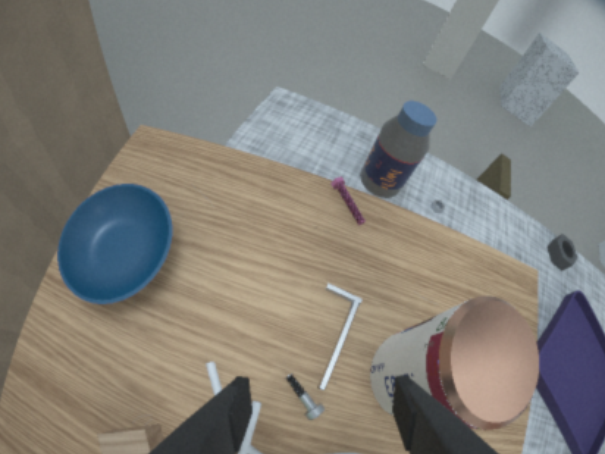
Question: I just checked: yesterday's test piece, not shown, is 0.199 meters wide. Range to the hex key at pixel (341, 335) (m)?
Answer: 0.231 meters.

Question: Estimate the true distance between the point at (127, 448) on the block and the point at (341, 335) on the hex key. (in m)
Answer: 0.175 meters.

